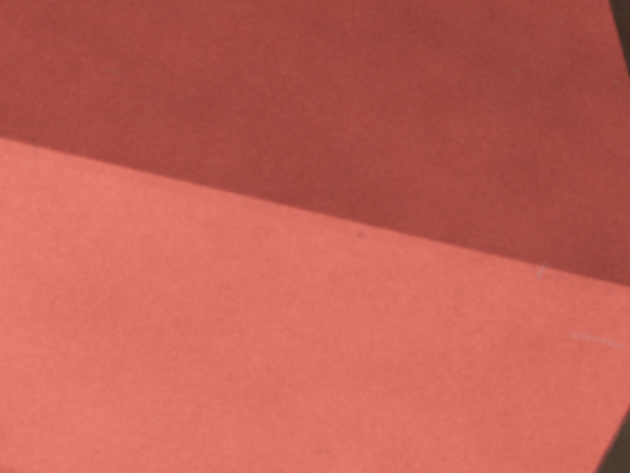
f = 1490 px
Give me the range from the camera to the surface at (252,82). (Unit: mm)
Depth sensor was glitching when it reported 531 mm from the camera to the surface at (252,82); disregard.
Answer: Looks like 155 mm.
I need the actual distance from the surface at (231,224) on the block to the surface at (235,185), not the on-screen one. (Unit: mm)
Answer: About 4 mm apart.
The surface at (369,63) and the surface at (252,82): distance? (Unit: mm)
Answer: About 16 mm, straight-line.
